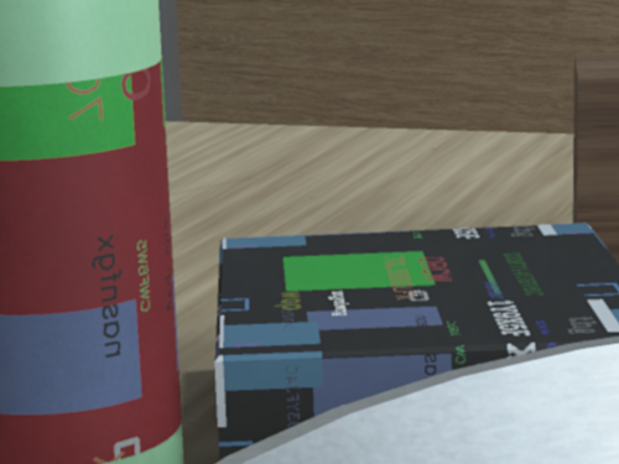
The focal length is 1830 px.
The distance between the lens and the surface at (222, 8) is 423.3 cm.
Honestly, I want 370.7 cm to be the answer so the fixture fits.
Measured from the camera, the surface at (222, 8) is 423.3 cm away.
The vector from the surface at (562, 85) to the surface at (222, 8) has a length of 87.5 cm.
